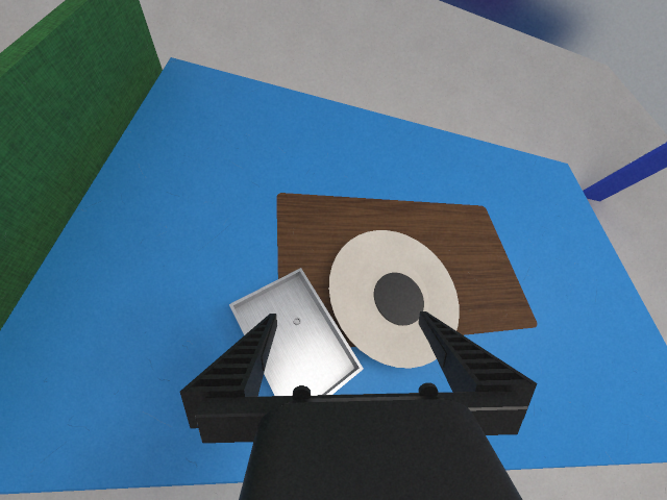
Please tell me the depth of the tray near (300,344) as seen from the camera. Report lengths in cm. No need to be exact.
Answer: Approx. 34 centimeters
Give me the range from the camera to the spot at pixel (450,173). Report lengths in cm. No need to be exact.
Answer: Approx. 59 centimeters
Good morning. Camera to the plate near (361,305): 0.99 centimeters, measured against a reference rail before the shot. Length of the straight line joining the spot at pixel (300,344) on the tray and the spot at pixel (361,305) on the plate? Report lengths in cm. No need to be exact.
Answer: Approx. 11 centimeters
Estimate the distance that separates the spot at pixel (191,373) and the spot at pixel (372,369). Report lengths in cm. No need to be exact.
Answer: Approx. 23 centimeters
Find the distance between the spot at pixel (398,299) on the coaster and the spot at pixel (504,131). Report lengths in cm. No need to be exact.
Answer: Approx. 260 centimeters
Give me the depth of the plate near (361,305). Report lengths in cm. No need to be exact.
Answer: I think there's been a mix-up: it looks like 38 centimeters, not 0.99 centimeters.
